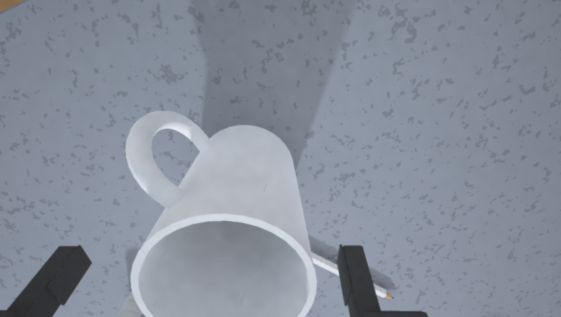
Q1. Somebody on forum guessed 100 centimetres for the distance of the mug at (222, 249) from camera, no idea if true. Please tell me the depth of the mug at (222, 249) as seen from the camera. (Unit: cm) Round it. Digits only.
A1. 18

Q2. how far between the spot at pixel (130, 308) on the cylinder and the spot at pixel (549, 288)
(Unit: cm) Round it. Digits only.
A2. 41

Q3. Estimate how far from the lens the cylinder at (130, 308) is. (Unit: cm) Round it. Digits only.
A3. 24

